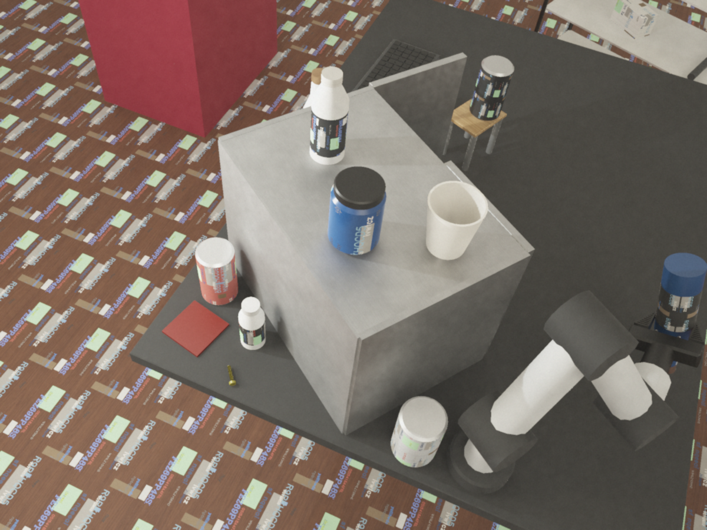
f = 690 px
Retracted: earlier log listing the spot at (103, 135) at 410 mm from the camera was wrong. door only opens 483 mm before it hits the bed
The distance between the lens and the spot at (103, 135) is 2489 mm.
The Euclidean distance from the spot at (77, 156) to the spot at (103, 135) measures 132 mm.
